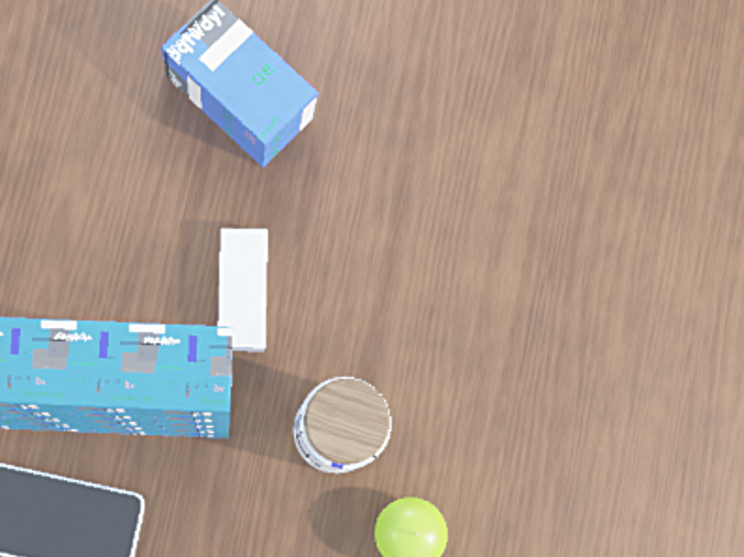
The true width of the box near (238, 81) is 81 millimetres.
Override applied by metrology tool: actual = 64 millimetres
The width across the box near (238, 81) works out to 64 millimetres.
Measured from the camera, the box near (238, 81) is 883 millimetres away.
